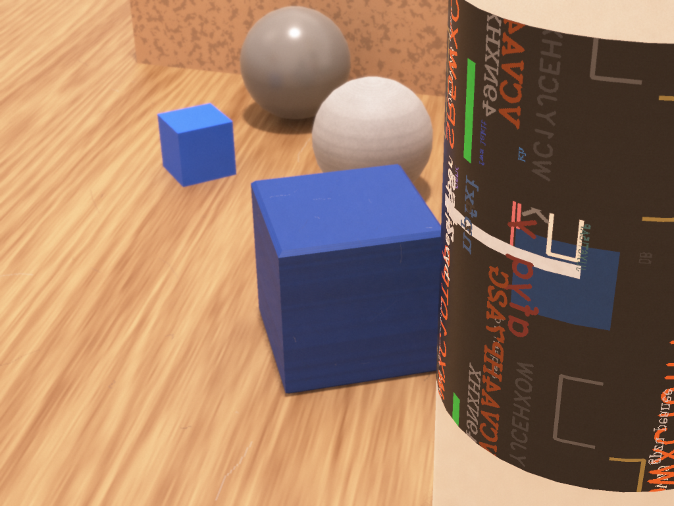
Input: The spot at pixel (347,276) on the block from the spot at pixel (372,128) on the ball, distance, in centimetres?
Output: about 9.3 centimetres
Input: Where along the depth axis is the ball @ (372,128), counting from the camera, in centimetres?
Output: about 33 centimetres
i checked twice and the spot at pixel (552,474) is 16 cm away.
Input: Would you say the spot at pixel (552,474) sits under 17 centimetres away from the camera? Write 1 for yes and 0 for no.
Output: 1
